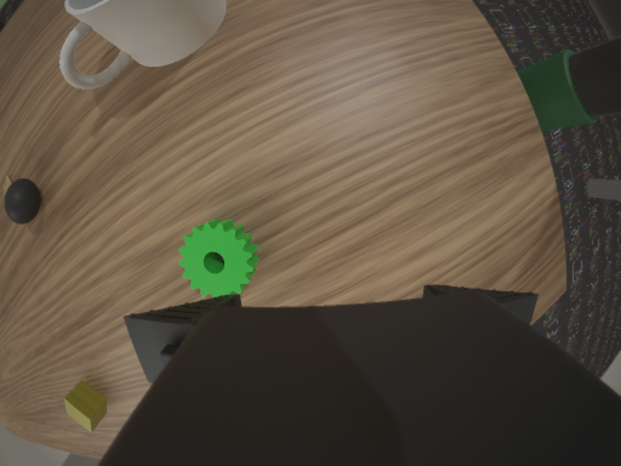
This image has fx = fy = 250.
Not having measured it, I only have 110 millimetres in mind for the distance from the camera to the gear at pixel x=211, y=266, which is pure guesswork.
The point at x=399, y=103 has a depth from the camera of 150 millimetres.
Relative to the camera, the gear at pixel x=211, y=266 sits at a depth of 149 millimetres.
